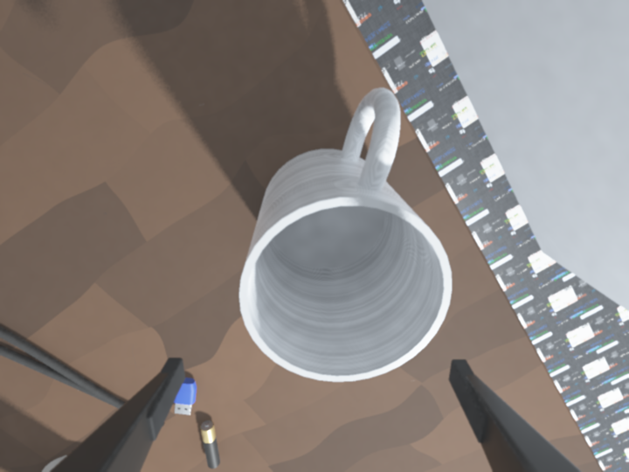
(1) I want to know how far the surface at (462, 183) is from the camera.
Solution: About 0.915 m from the camera.
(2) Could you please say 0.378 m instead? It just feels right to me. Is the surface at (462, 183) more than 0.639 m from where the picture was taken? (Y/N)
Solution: Y
